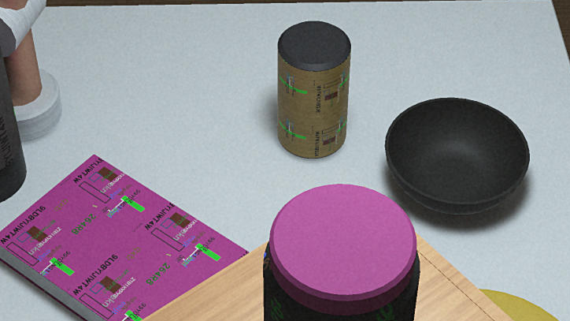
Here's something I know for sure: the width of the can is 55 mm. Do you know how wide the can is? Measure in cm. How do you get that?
Actual size = 5.5 cm (as stated)
So the width is 5.5 cm.
